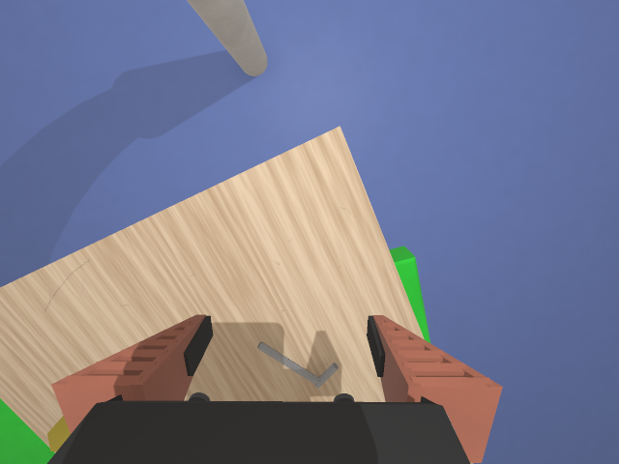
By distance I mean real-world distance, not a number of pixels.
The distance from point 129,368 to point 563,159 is 54.1 in.
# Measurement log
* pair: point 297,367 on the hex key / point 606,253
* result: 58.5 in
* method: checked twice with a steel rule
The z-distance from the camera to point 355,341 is 9.4 in.
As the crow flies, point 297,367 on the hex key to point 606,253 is 58.5 in.
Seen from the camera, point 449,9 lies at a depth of 34.5 in.
